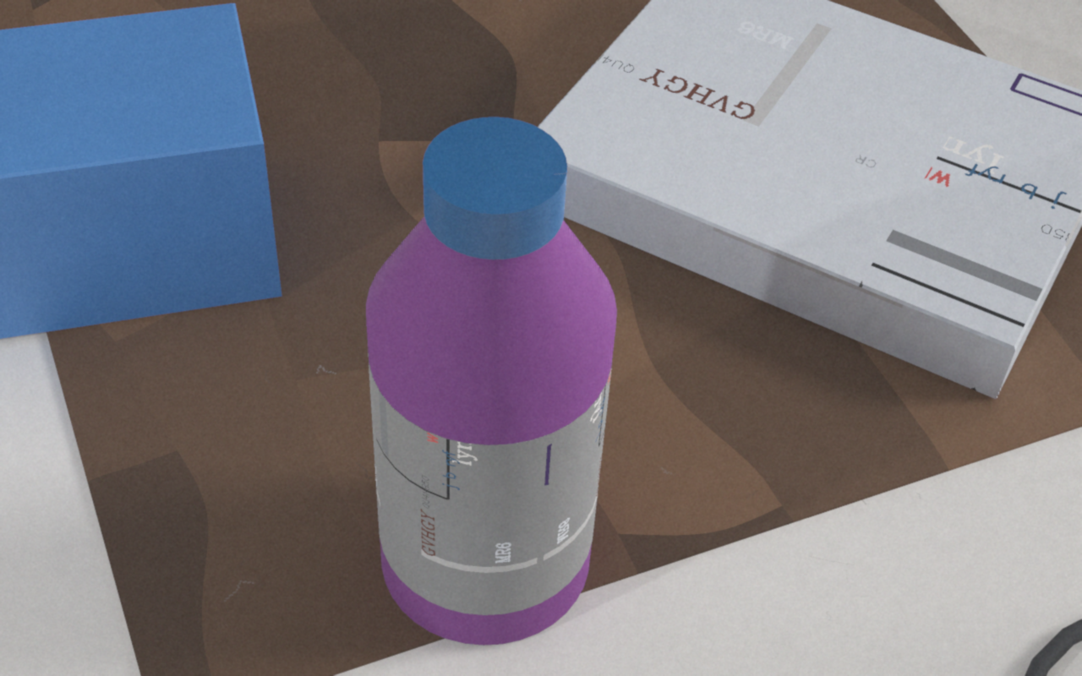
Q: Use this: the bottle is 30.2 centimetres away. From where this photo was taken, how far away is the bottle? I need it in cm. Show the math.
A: Distance = 30.2 cm (from the question)
So the depth is 30.2 cm.
